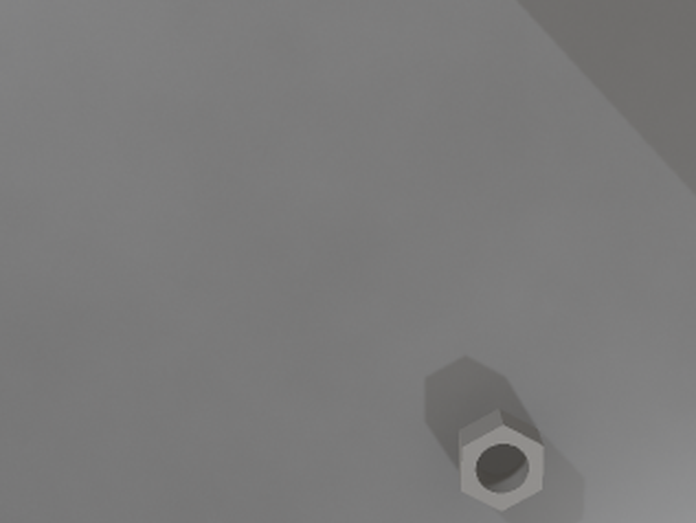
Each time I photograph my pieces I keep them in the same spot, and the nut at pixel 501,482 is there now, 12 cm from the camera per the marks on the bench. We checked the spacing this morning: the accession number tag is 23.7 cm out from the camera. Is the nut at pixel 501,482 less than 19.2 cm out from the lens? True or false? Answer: True
